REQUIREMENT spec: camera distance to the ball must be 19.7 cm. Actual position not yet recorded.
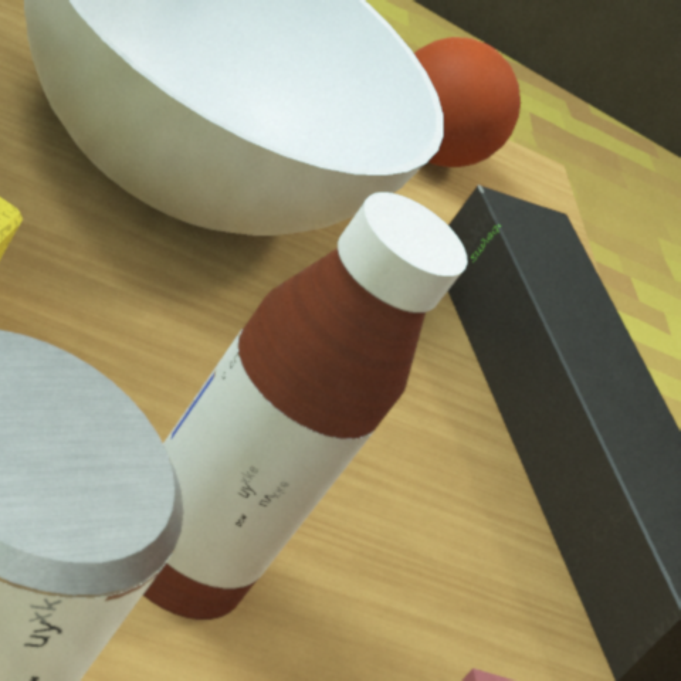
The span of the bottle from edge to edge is 4.4 cm.
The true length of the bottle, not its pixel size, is 13.6 cm.
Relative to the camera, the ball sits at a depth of 74.5 cm.
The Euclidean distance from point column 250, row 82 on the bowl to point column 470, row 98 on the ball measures 9.9 cm.
